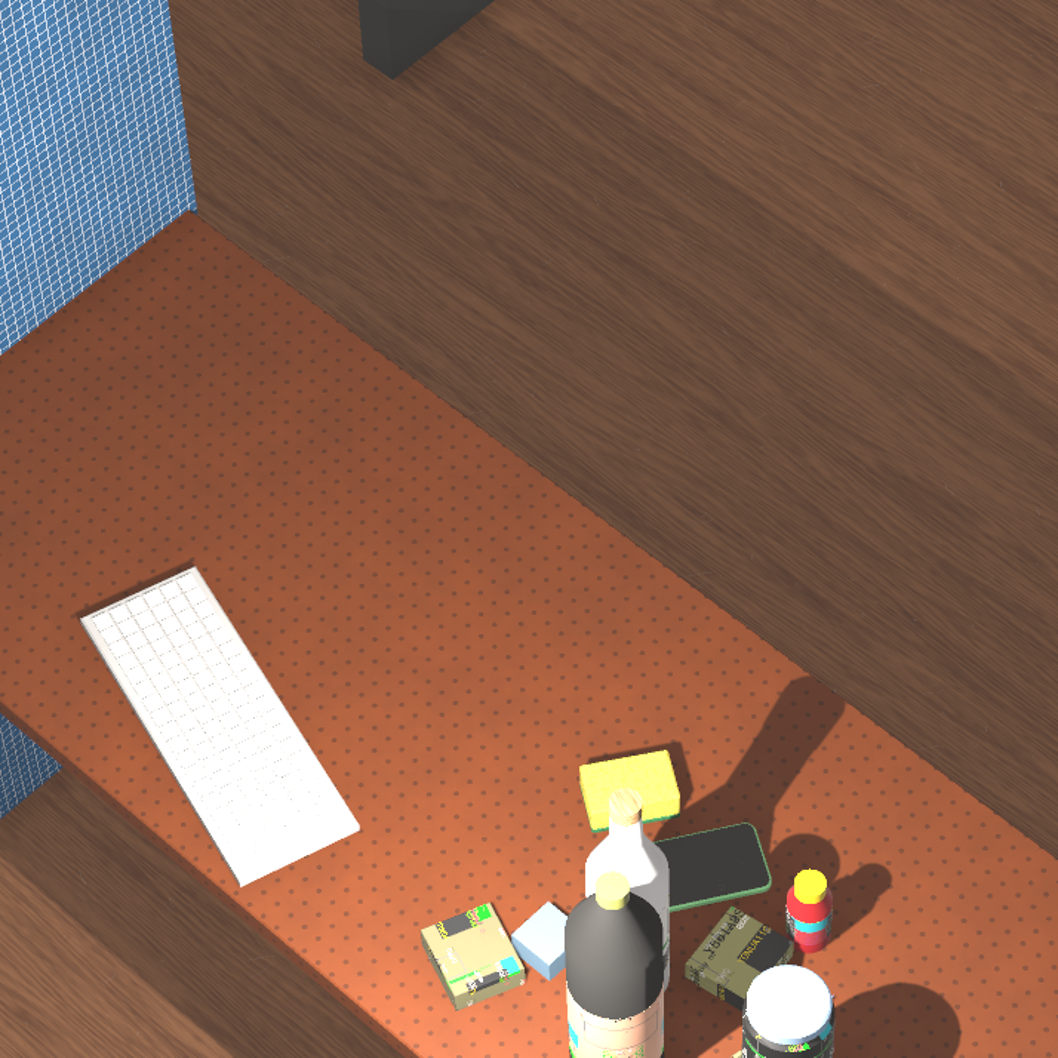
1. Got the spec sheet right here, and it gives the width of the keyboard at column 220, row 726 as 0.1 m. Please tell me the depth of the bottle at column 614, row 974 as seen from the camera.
The scene depth at the bottle at column 614, row 974 is 2.97 m.
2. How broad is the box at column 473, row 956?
The span of the box at column 473, row 956 from edge to edge is 0.06 m.
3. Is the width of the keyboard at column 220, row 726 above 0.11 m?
no
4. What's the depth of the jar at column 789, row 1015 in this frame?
The jar at column 789, row 1015 sits 3.01 m from the camera.
